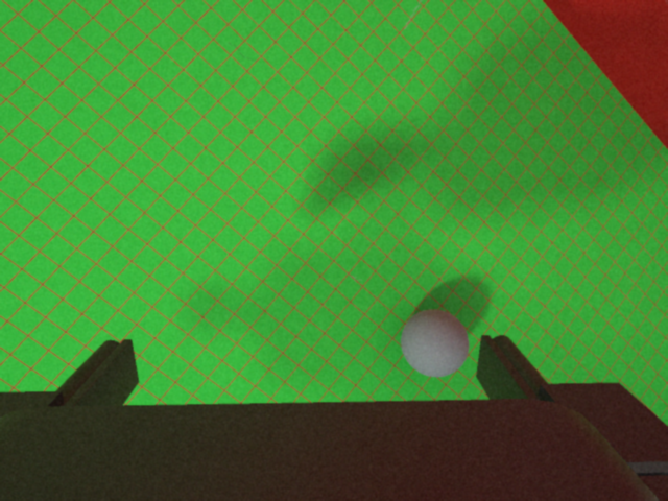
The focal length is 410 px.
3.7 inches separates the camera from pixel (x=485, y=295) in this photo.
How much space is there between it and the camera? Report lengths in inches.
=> 3.7 inches
